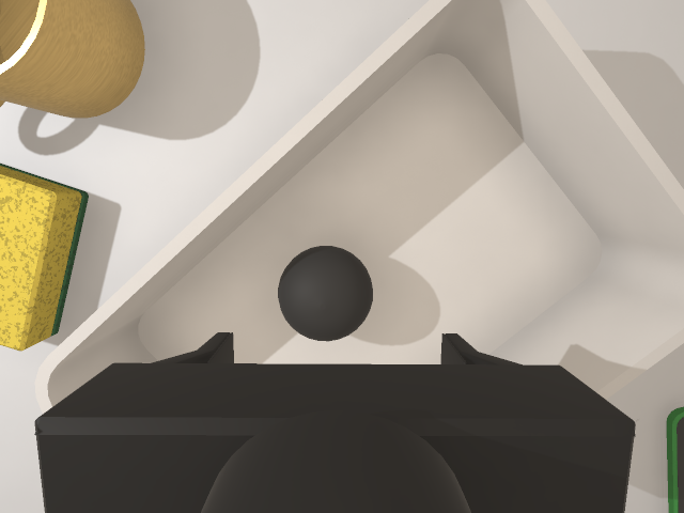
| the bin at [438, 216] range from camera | 256 millimetres |
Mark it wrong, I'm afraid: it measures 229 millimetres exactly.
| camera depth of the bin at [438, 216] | 229 millimetres |
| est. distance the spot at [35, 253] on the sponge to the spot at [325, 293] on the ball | 157 millimetres |
